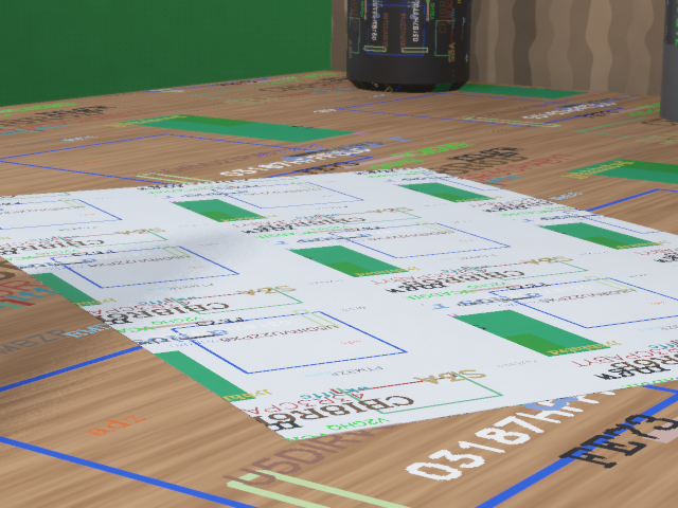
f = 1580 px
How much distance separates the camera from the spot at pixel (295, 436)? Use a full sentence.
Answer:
Measured from the camera, the spot at pixel (295, 436) is 311 mm away.
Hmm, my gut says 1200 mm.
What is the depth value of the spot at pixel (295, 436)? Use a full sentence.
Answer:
In camera coordinates, the spot at pixel (295, 436) has a depth of 311 mm.
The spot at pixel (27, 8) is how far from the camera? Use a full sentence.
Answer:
The range from the camera to the spot at pixel (27, 8) is 3987 mm.
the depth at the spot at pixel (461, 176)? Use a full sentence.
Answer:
Seen from the camera, the spot at pixel (461, 176) lies at a depth of 641 mm.
